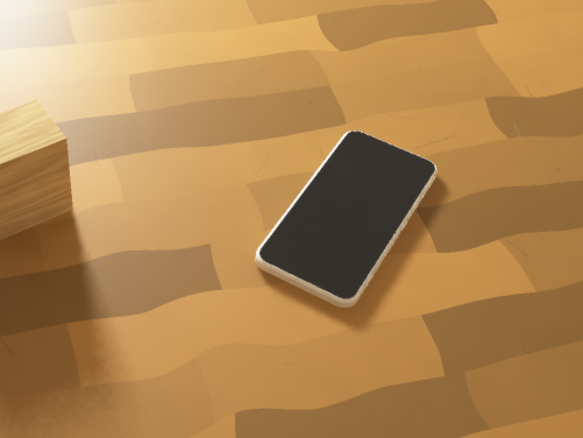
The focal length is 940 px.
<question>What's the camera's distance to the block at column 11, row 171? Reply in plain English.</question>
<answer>Relative to the camera, the block at column 11, row 171 sits at a depth of 57.1 centimetres.</answer>
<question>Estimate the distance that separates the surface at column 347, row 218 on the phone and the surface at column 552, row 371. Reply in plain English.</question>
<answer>From the surface at column 347, row 218 on the phone to the surface at column 552, row 371 it is 16.1 centimetres.</answer>
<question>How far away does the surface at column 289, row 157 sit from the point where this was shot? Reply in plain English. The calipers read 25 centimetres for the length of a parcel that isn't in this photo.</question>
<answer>The distance from the camera to the surface at column 289, row 157 is 68.7 centimetres.</answer>
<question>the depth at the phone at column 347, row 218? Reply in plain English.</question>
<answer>Along the camera's viewing axis, the phone at column 347, row 218 is 64.2 centimetres out.</answer>
